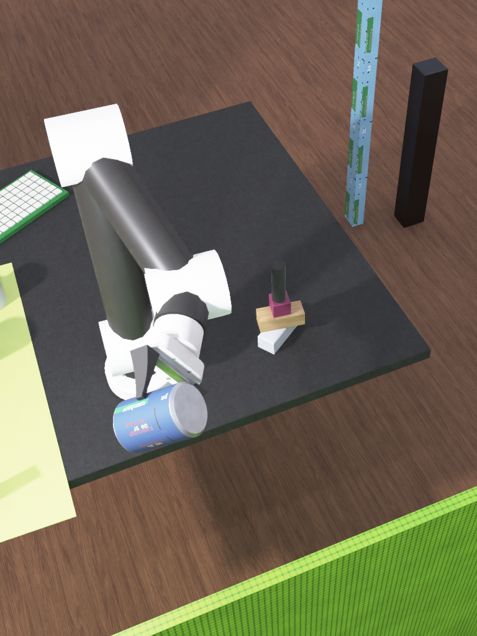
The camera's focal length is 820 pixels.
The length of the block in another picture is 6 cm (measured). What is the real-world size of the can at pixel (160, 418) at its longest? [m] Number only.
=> 0.125
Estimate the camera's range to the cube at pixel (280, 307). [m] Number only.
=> 1.475
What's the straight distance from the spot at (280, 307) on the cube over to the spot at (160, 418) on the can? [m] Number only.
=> 0.486
